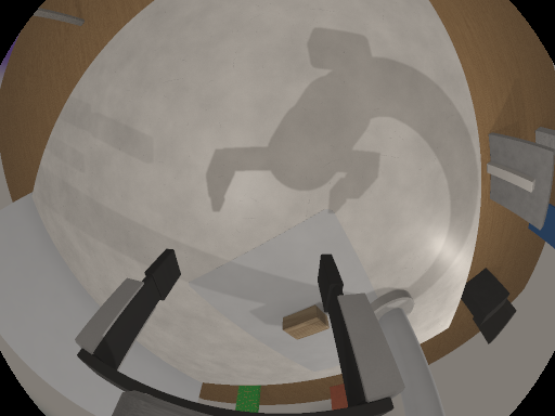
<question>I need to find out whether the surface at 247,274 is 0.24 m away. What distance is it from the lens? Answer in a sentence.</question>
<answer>The camera is 0.234 m from the surface at 247,274.</answer>
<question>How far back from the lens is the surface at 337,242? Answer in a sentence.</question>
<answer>I'd estimate 0.211 m.</answer>
